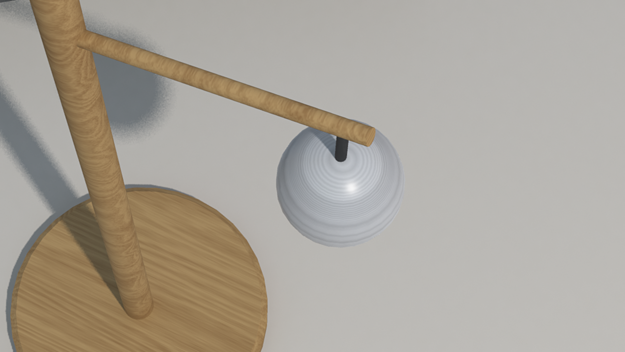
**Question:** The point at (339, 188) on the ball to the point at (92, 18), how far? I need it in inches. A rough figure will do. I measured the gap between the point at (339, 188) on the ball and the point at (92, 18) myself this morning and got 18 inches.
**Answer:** 18

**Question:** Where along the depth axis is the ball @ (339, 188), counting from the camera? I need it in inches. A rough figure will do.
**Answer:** 22

